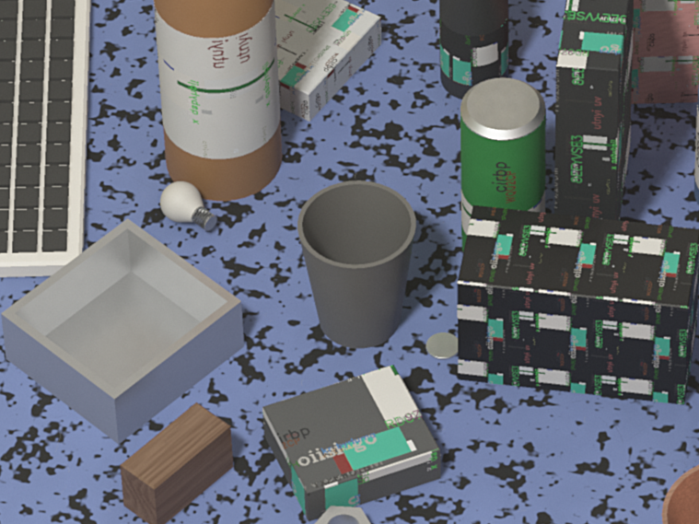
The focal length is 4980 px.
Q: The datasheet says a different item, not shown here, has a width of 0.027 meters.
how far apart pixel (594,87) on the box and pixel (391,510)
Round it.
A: approx. 0.3 meters
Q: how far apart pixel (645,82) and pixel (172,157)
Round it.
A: approx. 0.3 meters
